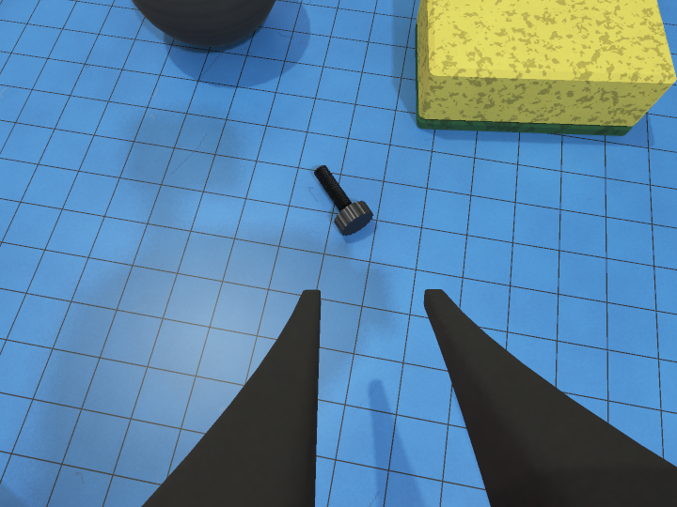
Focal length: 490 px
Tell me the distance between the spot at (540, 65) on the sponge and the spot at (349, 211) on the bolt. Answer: approximately 88 mm
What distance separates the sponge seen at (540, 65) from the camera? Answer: approximately 179 mm
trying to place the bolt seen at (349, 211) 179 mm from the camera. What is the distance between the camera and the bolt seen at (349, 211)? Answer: approximately 182 mm
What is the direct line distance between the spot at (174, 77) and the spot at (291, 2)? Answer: approximately 69 mm
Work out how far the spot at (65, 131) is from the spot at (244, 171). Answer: approximately 82 mm
